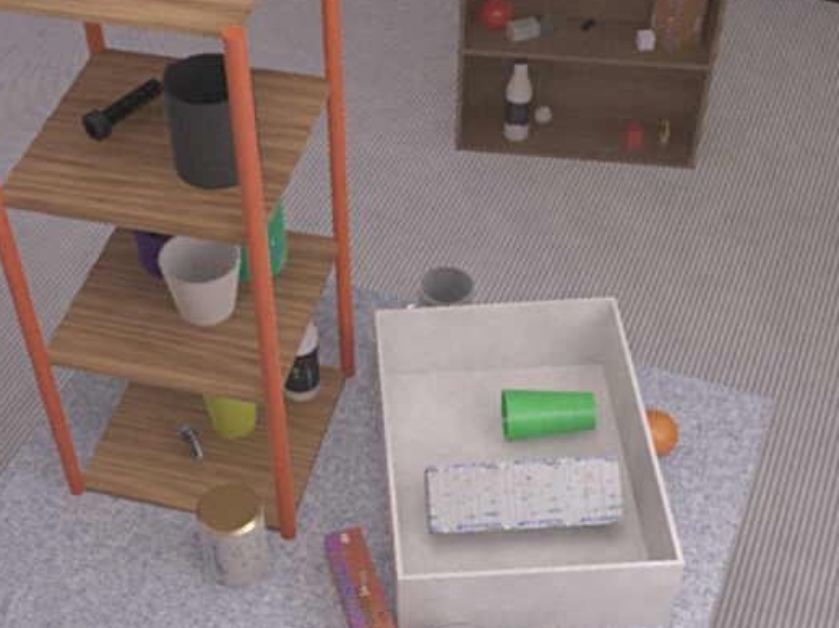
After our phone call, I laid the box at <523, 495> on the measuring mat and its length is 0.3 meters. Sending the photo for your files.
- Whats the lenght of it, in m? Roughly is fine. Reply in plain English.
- 0.3 meters.
